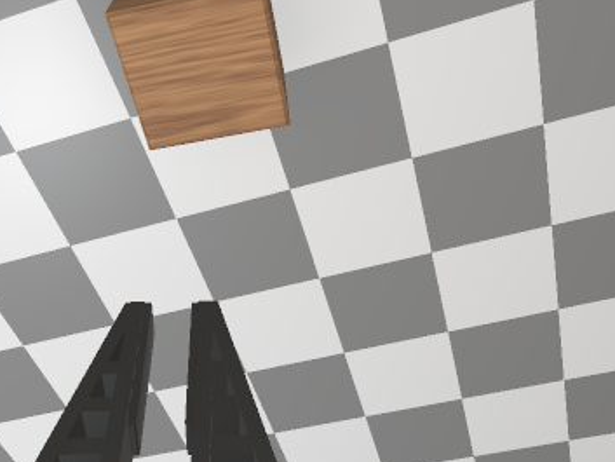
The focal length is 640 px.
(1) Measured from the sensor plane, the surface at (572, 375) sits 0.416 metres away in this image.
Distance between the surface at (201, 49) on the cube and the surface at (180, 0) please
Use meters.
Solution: 0.018 metres
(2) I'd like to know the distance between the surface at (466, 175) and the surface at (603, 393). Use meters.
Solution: 0.193 metres
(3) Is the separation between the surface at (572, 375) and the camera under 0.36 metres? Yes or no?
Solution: no
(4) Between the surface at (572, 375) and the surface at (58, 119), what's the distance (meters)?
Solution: 0.332 metres
